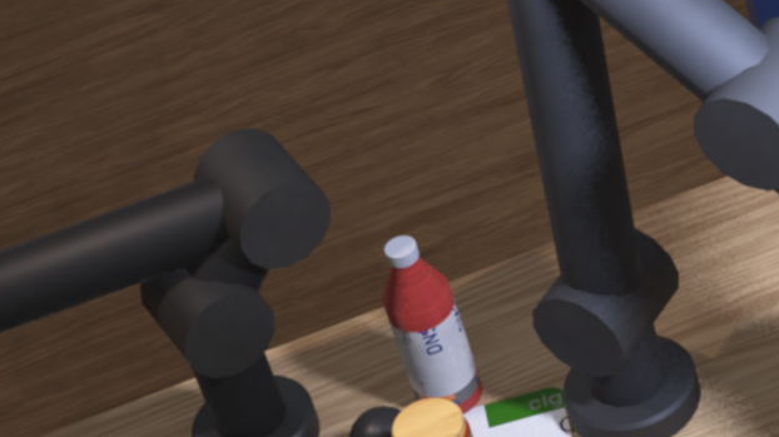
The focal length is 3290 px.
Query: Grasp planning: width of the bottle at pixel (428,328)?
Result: about 0.06 m
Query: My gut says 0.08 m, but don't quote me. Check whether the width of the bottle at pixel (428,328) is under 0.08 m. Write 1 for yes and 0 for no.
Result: 1
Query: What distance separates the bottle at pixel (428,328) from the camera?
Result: about 3.09 m
